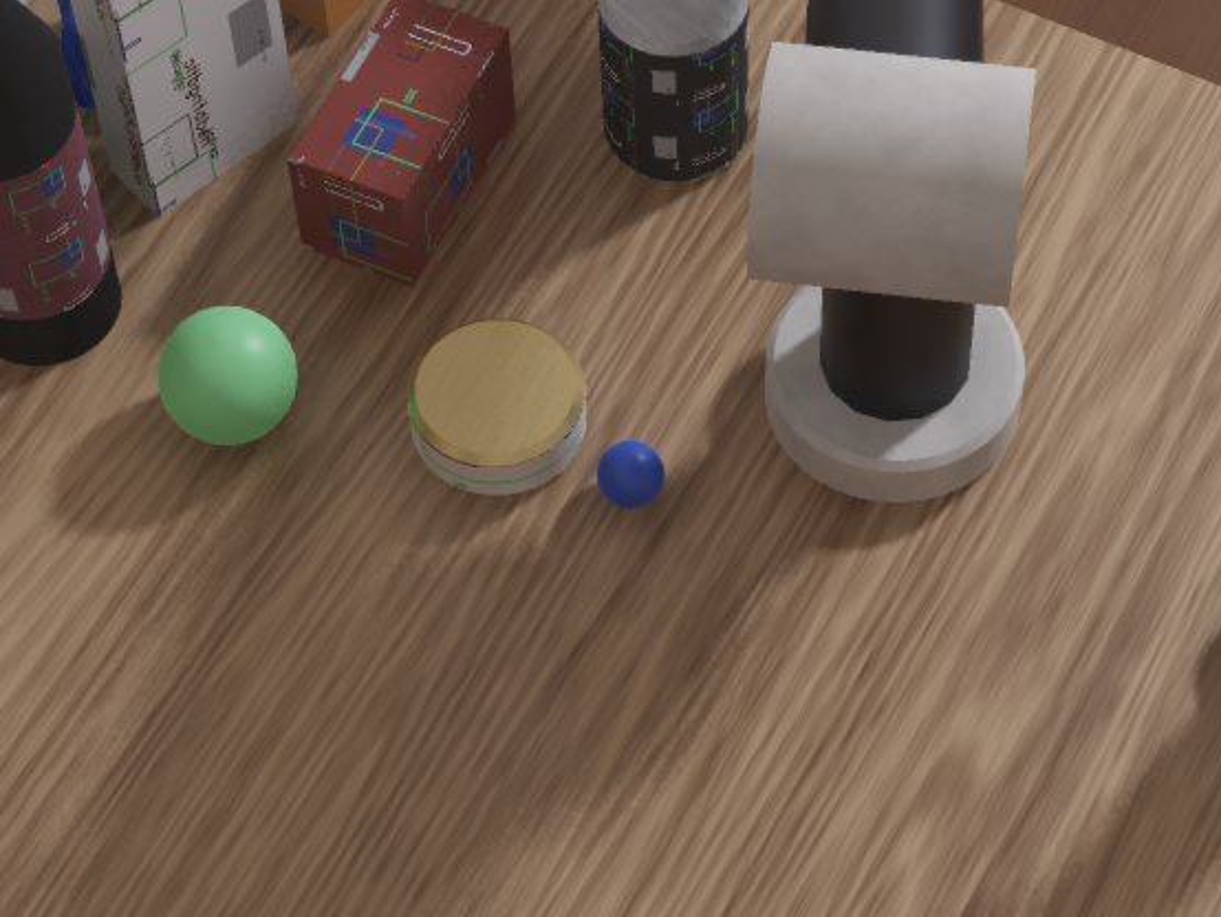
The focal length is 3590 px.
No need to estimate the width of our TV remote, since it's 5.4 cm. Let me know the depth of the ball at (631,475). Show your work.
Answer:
Physical size ≈ 3.1 cm
Opposite edges: (598, 475), (664, 475)
Apparent size = 664 − 598 = 66 px
Distance from the camera = focal length × physical size ÷ apparent size = 3590 × 3.1 ÷ 66 = 168.6 cm
